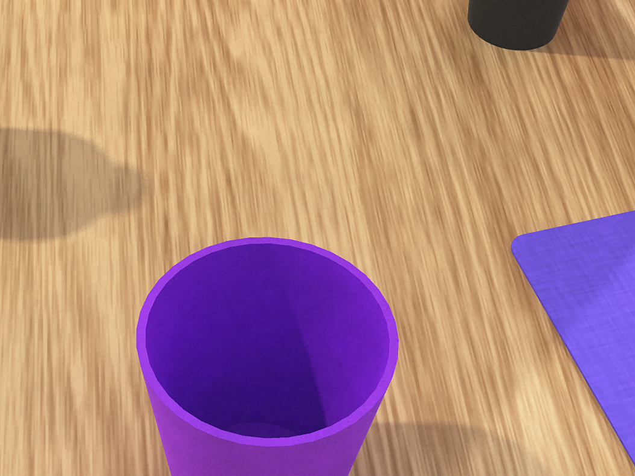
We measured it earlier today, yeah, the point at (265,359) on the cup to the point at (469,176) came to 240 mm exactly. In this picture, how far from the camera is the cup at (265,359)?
About 661 mm.
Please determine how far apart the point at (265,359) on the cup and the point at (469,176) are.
240 mm.
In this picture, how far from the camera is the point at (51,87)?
About 865 mm.
